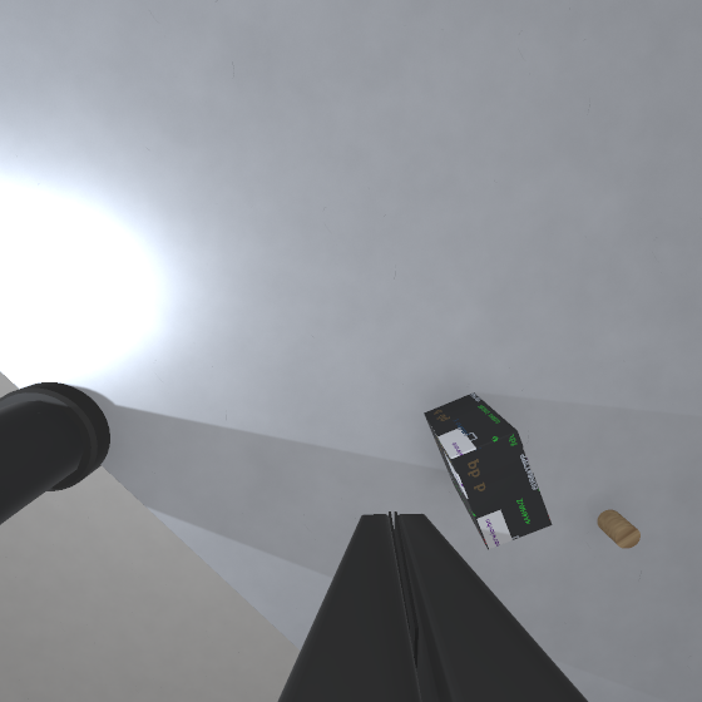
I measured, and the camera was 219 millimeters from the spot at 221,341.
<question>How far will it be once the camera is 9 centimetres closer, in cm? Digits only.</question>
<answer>12.9</answer>
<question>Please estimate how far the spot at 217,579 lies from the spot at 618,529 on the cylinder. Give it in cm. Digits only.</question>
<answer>78.3</answer>
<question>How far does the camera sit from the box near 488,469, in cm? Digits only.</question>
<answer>17.2</answer>
